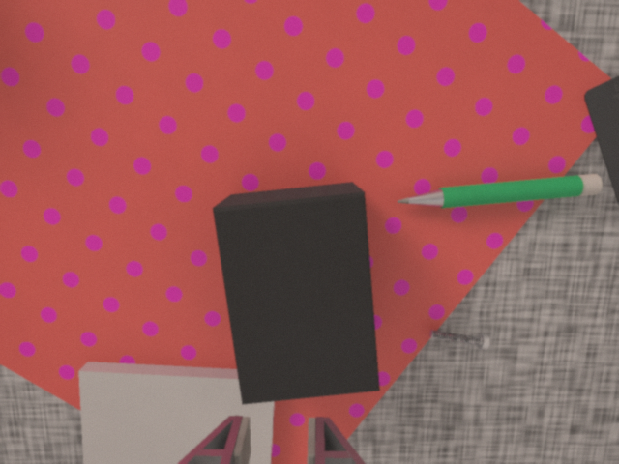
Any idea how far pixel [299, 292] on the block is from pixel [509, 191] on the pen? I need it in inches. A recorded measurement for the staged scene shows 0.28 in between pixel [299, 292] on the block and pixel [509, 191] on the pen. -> It looks closer to 4.2 in, so I'd double-check that 0.28 in.
